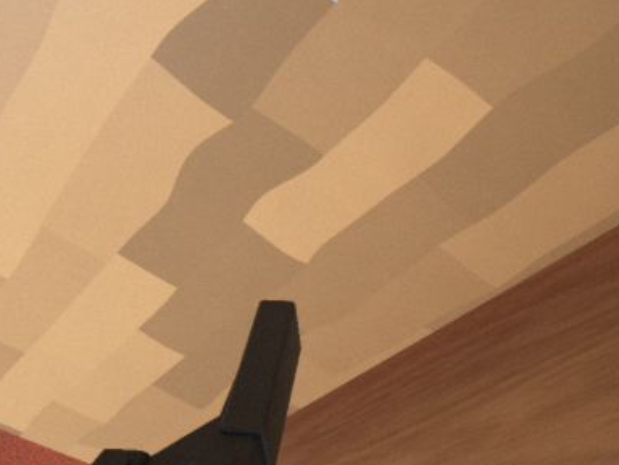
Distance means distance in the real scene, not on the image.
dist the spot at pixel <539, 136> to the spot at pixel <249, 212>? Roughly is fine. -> 20 centimetres
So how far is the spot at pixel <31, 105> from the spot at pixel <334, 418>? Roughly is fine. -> 42 centimetres
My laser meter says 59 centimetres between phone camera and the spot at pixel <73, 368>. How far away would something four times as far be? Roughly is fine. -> 236 centimetres
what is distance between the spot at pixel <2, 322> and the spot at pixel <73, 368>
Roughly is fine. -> 8 centimetres
